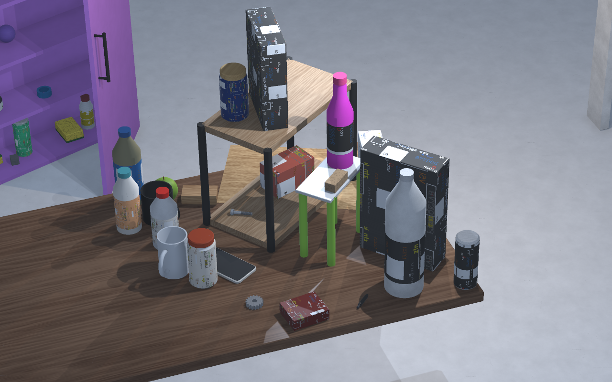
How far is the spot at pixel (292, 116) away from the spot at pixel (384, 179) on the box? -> About 0.26 m
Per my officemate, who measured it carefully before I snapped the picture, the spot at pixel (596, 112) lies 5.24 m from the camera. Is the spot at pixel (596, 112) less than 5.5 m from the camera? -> Yes
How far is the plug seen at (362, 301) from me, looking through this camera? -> About 3.49 m
